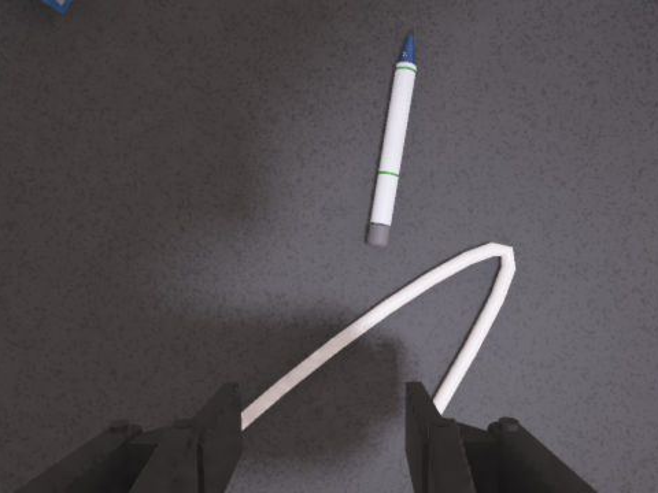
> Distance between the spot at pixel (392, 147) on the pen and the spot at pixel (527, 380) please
10.4 cm
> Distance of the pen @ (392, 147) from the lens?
20.5 cm
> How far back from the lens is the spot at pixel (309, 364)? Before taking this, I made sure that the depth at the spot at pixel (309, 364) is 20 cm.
20 cm
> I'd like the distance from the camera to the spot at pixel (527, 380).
20.4 cm
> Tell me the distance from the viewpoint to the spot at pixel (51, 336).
20.7 cm
